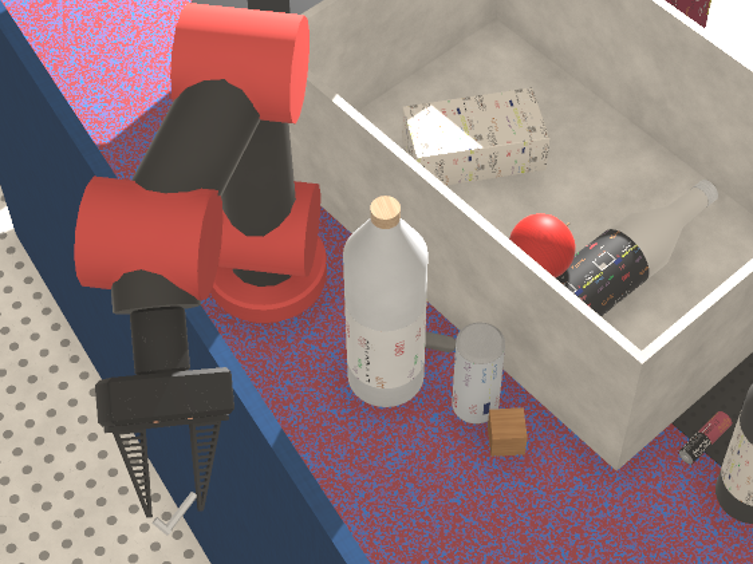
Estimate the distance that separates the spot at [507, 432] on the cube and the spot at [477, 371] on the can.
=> Approximately 9 cm.
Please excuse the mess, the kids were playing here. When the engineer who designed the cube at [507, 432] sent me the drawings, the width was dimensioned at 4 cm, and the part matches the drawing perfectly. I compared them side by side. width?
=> 4 cm, going by the figure you gave.
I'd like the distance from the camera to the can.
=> The camera is 163 cm from the can.
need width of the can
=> 5 cm
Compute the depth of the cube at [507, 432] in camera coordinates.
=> The camera is 167 cm from the cube at [507, 432].
